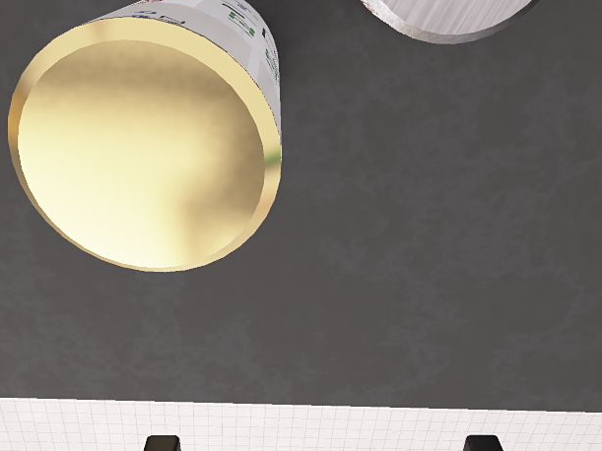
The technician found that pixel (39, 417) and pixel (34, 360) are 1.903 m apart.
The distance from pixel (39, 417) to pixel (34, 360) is 1.903 m.
